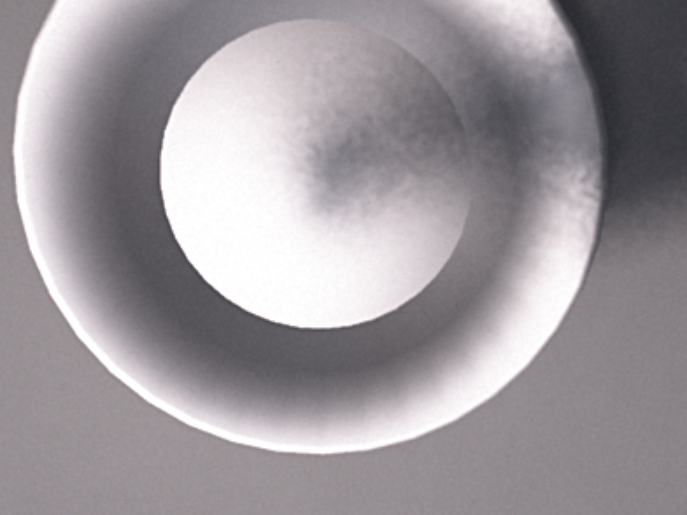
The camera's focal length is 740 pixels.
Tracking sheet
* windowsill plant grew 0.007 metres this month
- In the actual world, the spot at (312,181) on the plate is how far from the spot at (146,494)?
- 0.149 metres
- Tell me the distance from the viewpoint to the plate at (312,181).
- 0.256 metres
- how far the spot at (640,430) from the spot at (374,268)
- 0.123 metres
